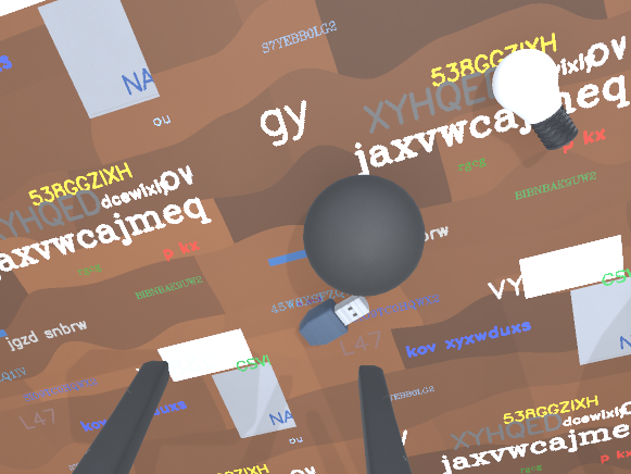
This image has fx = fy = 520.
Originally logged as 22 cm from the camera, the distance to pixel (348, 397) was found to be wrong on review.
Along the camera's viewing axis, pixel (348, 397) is 23.9 cm out.
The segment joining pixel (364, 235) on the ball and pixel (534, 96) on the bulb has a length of 7 cm.
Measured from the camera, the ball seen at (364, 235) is 16.2 cm away.
